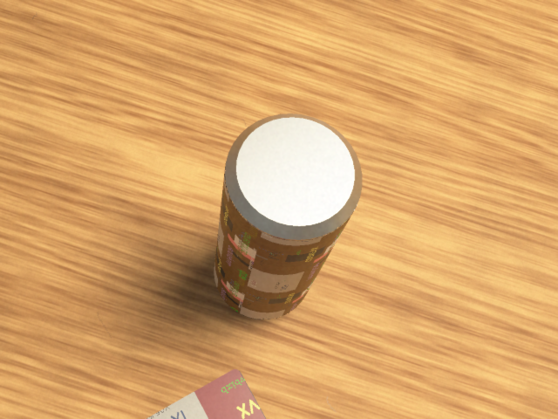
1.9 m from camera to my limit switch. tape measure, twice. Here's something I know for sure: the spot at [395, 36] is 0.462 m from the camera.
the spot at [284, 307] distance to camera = 0.36 m.
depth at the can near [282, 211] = 0.261 m.
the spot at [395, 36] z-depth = 0.462 m.
